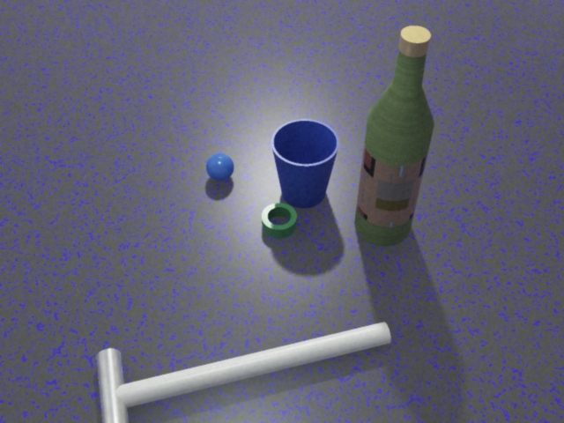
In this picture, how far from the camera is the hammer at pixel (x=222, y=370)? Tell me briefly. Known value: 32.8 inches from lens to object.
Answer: Depth: 32.8 inches.
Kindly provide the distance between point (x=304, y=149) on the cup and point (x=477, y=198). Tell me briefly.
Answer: 11.4 inches
